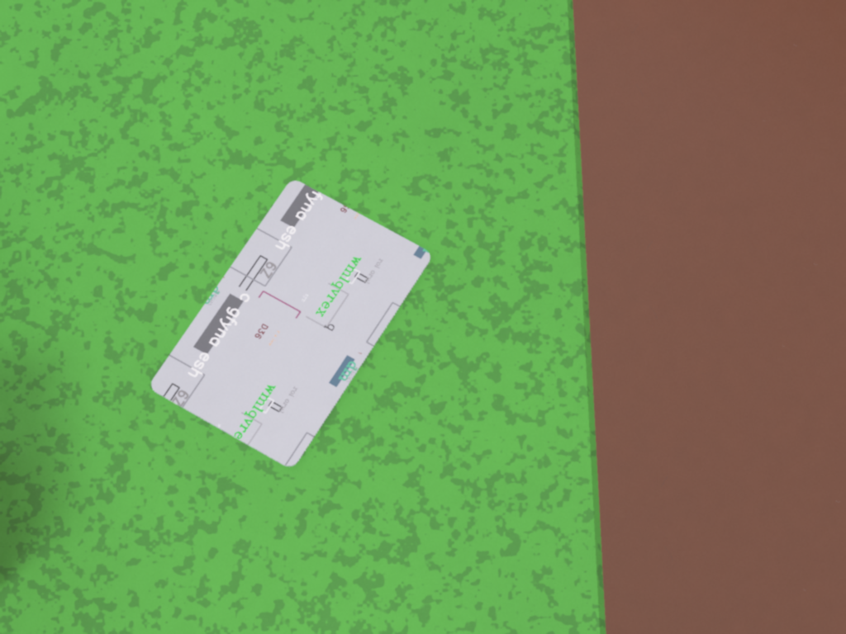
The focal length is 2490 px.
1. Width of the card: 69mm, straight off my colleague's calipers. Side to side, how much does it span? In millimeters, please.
The card has a width of 69 mm.
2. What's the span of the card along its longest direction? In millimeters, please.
Along its longest axis, the card measures 110 mm.
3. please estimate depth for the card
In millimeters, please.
Along the camera's viewing axis, the card is 1021 mm out.
